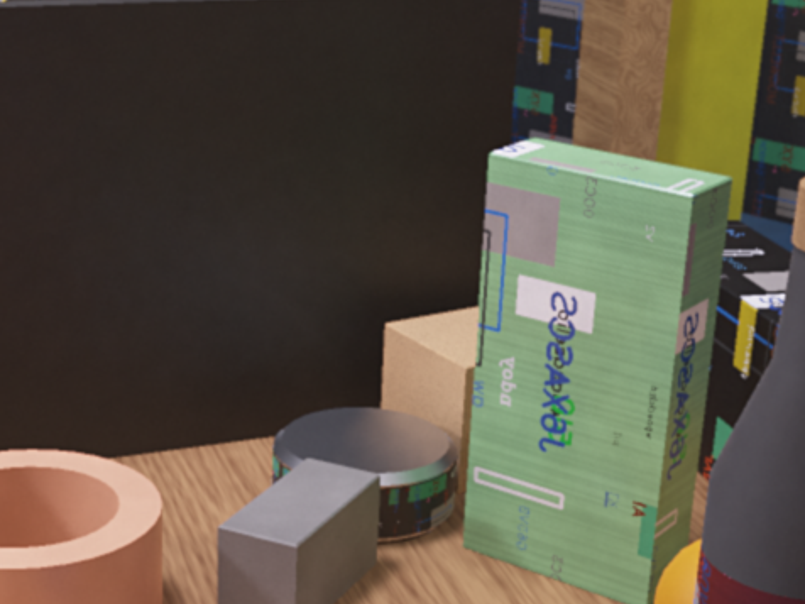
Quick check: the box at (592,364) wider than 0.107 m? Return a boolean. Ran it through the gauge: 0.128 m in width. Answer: True
